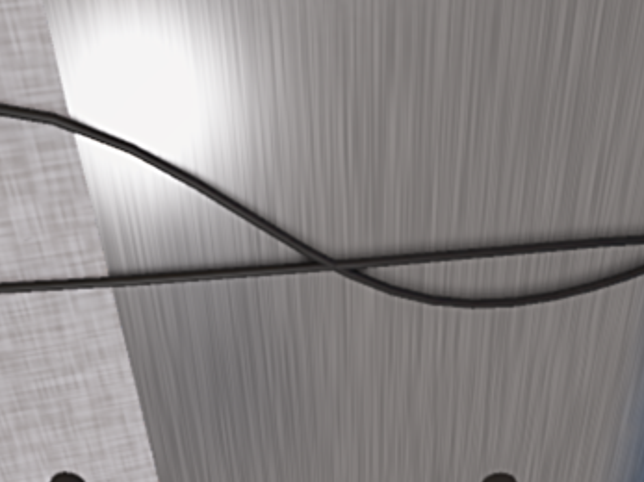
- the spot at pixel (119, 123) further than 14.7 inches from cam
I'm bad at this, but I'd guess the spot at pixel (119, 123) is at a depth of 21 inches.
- nope
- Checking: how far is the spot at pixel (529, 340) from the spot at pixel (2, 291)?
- 8.9 inches
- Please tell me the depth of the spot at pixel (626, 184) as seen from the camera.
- 13.1 inches
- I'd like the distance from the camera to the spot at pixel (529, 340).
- 14.2 inches
